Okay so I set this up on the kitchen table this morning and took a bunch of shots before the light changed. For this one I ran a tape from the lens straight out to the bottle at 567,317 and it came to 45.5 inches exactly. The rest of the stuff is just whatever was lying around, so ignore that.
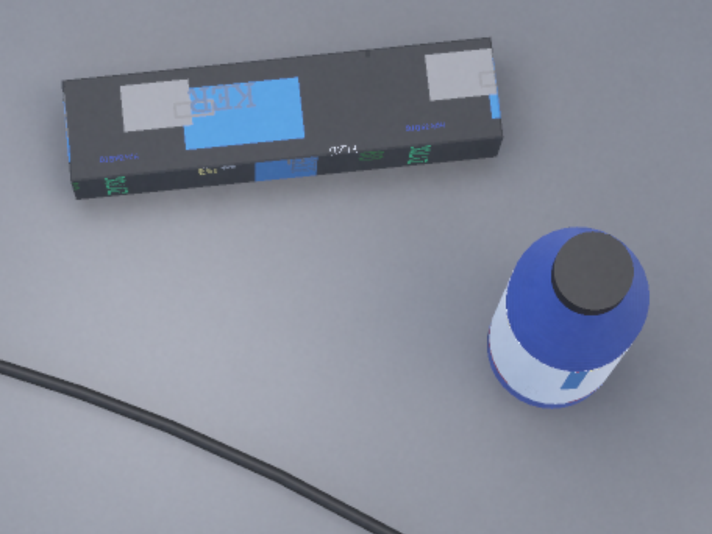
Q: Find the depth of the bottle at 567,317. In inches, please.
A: 45.5
